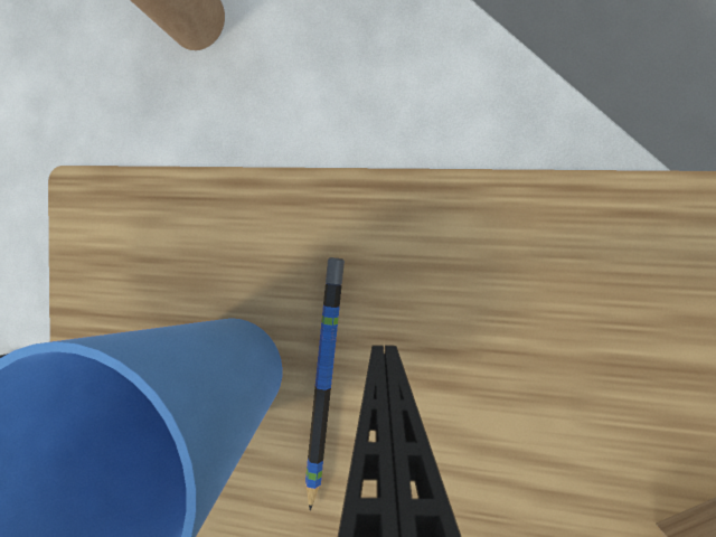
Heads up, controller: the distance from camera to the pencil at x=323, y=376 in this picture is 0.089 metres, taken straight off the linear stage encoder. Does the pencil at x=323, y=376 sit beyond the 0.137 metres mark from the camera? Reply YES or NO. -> NO
